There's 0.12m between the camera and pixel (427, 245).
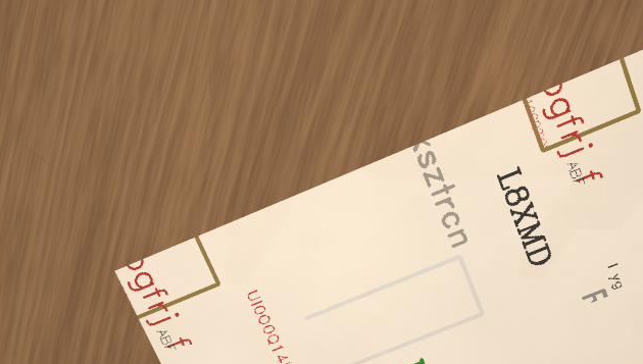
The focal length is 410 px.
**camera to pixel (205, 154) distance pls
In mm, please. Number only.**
121

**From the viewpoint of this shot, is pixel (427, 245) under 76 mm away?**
No.

